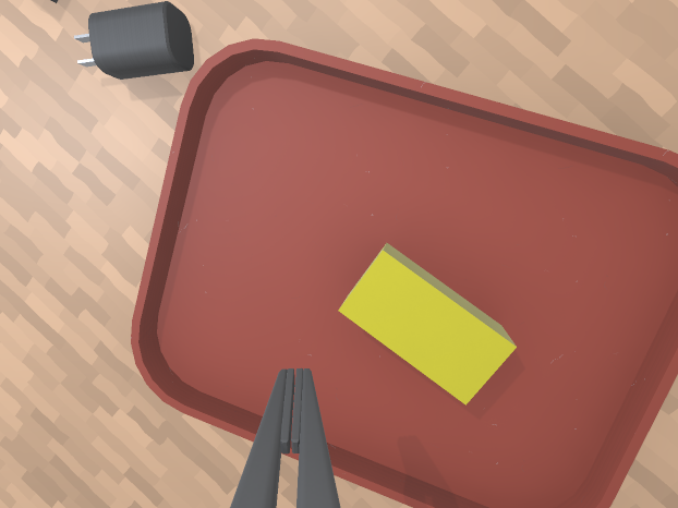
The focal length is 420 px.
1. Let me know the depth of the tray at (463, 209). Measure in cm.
about 21.6 cm
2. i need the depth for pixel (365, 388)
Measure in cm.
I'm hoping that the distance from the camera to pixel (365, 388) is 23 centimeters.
about 23.8 cm
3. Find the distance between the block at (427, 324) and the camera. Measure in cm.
about 19.4 cm
